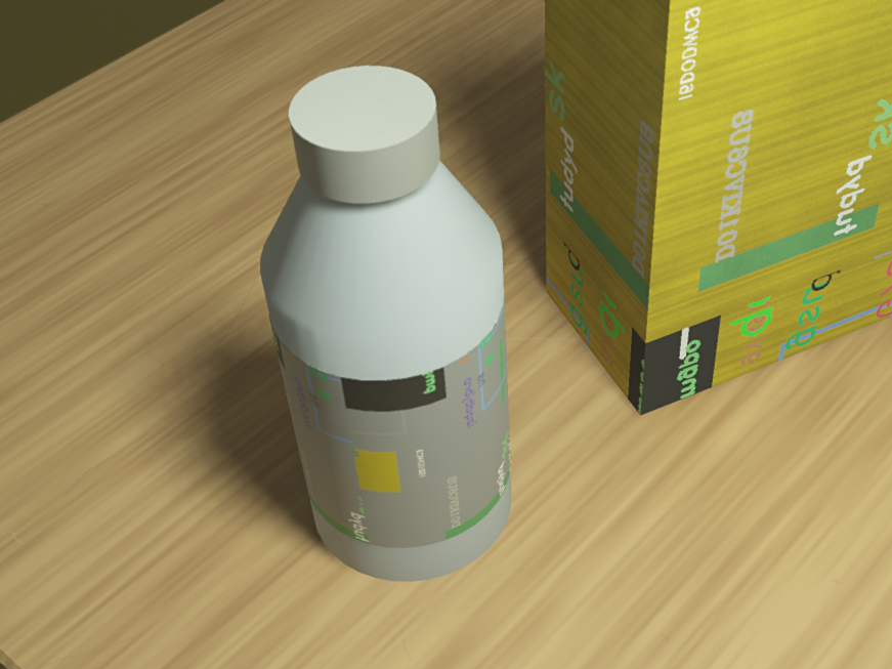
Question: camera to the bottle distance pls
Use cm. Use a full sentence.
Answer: The range from the camera to the bottle is 27.6 cm.

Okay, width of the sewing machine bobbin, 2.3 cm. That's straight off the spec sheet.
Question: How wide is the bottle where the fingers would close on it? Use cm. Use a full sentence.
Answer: The width of the bottle is 5.3 cm.

